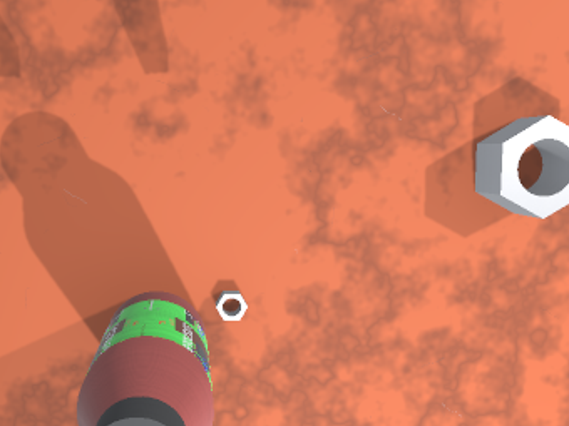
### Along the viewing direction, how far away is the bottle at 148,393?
6.2 inches

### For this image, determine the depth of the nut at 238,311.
9.7 inches

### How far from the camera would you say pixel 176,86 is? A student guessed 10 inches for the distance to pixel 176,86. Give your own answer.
9.2 inches

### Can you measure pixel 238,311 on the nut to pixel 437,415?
4.5 inches

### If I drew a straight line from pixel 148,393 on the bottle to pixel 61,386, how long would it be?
4.3 inches

